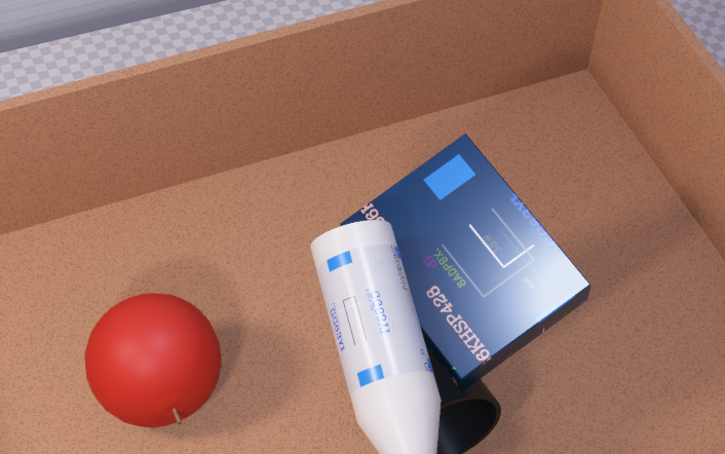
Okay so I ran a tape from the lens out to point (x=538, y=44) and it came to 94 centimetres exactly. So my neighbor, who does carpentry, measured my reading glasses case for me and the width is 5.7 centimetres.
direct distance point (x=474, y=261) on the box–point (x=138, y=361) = 16.1 centimetres
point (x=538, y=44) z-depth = 94 centimetres
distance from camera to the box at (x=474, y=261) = 75.3 centimetres
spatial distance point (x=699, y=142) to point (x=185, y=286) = 28.2 centimetres
